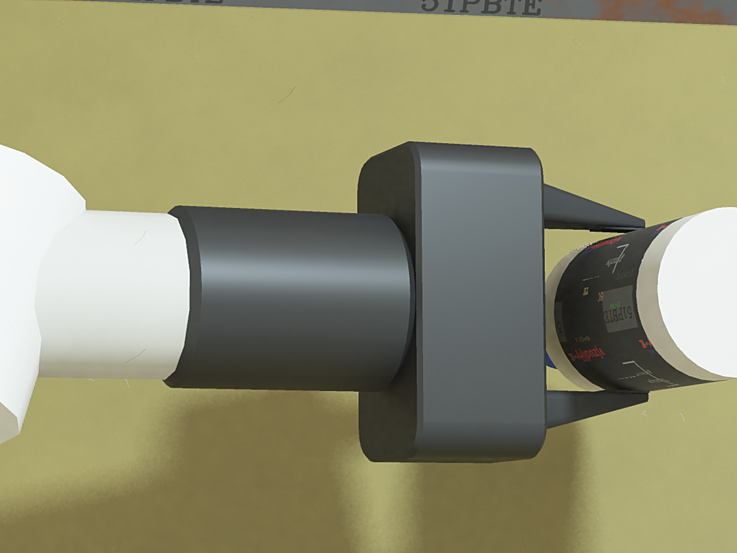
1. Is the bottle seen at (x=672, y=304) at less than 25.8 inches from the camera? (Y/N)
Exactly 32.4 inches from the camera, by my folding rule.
N
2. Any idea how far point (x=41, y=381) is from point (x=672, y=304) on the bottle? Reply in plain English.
Straight line: 11.8 inches.
